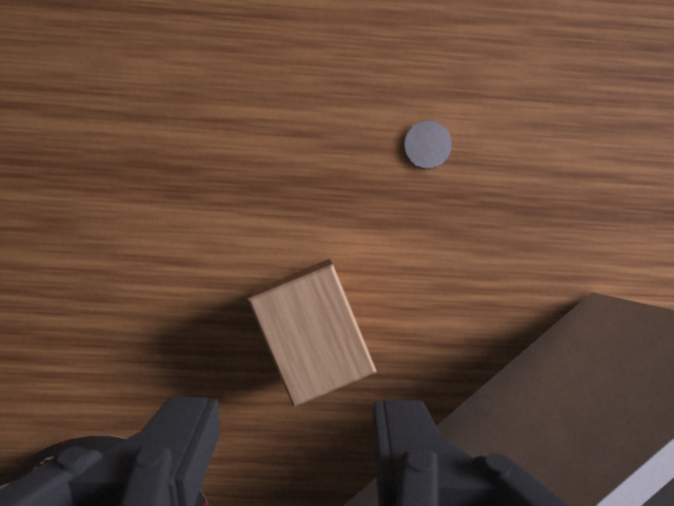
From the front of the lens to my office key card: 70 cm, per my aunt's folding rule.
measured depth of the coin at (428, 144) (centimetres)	17
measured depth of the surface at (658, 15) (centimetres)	17
